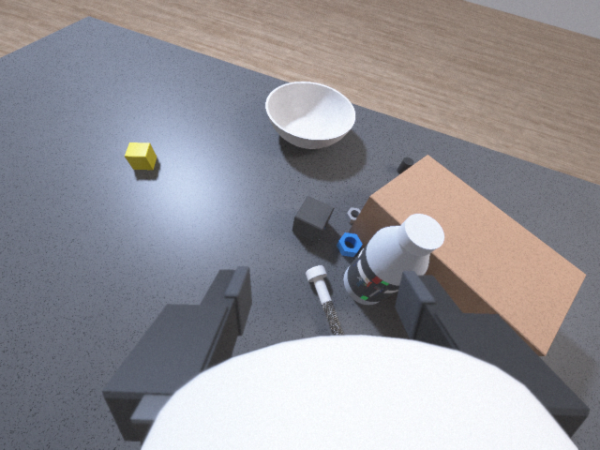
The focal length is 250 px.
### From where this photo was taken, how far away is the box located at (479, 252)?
About 23.6cm.

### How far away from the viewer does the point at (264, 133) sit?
About 40.4cm.

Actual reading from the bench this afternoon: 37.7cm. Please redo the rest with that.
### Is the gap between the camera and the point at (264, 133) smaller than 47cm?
Yes.

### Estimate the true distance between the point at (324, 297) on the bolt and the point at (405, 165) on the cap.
About 22.6cm.

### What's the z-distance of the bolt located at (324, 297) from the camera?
About 24.6cm.

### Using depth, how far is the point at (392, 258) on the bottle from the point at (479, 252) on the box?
About 9.7cm.

